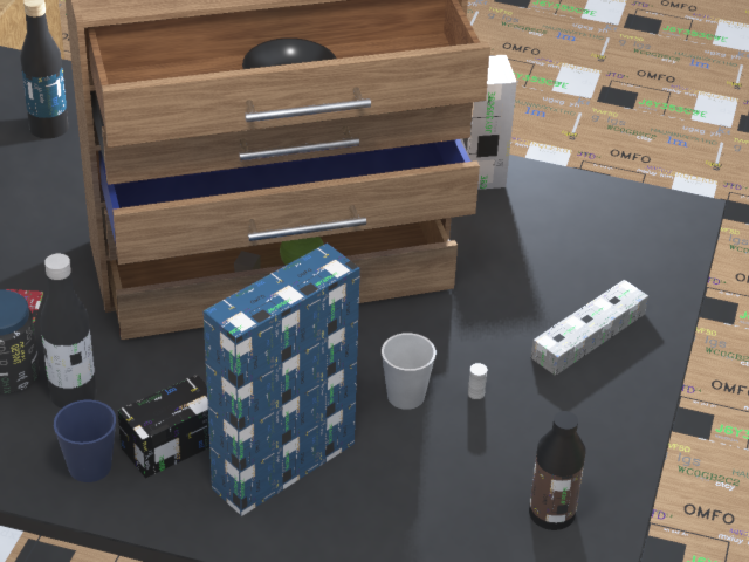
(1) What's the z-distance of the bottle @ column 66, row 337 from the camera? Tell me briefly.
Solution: It's about 217 centimetres away.
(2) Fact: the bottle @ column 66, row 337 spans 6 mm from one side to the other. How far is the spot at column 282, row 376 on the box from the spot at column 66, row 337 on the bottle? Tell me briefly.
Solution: 32 centimetres
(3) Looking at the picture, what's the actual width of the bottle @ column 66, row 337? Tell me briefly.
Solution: I think there's been a mix-up: it looks like 6 centimetres, not 6 mm.
